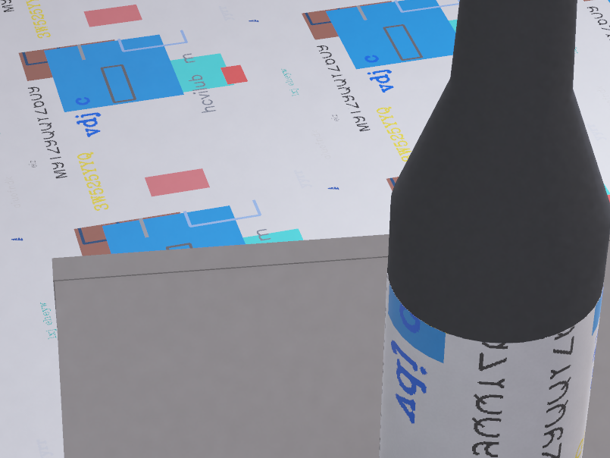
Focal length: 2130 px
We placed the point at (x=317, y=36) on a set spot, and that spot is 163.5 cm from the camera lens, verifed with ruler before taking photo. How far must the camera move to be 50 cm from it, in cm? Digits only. 113.5
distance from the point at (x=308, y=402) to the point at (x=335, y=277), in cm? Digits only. 5.6
